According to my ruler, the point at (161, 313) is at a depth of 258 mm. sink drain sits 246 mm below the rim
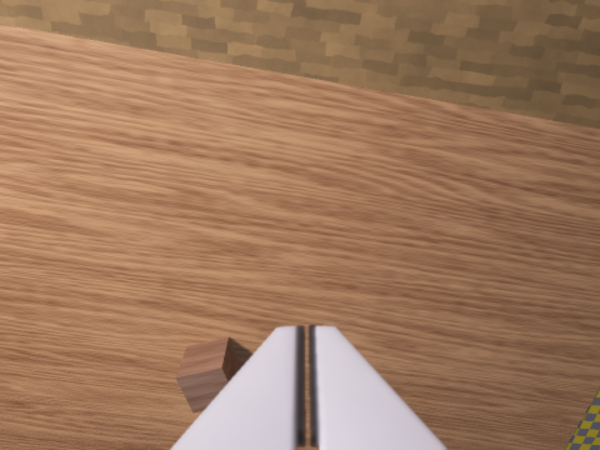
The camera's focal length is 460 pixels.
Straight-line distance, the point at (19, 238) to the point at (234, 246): 112 mm.
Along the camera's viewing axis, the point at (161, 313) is 258 mm out.
